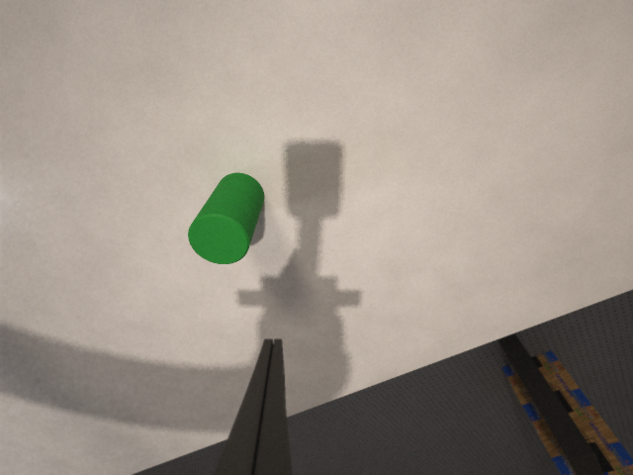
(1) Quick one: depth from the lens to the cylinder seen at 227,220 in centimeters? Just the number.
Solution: 15.7
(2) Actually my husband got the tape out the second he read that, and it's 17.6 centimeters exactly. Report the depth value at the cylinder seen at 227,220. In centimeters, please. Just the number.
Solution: 17.6
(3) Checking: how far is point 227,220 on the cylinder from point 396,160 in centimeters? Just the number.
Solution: 12.8
